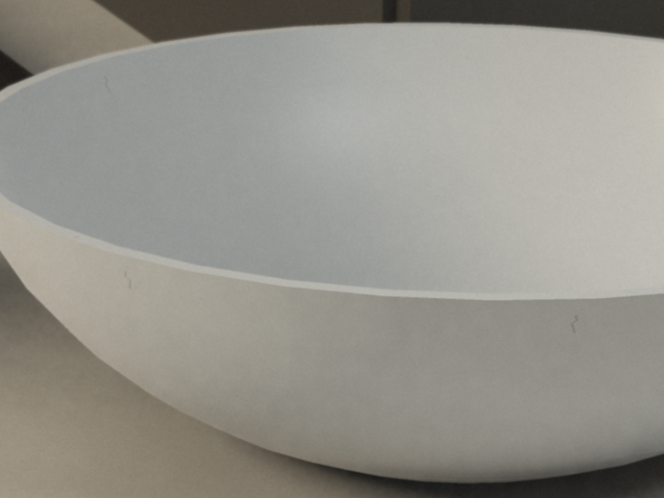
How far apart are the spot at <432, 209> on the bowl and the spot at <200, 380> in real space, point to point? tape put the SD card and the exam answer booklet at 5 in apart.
5.3 in
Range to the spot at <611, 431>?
15.8 in
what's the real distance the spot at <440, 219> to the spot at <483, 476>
4.6 in
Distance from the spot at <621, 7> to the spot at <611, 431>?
8.3 in
